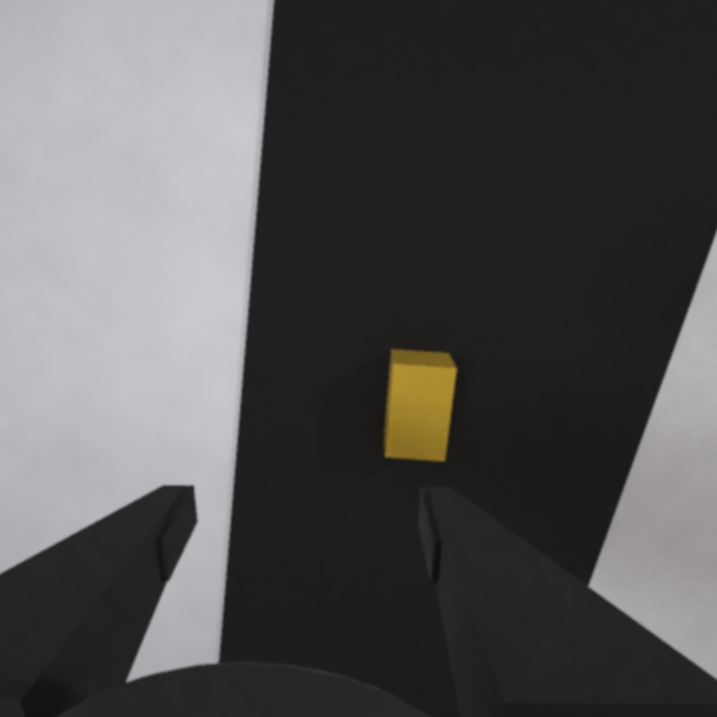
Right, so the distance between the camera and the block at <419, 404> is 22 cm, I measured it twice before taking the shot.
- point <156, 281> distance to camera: 23 cm
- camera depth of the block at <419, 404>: 22 cm
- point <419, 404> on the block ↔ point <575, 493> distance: 11 cm
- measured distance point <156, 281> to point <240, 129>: 8 cm
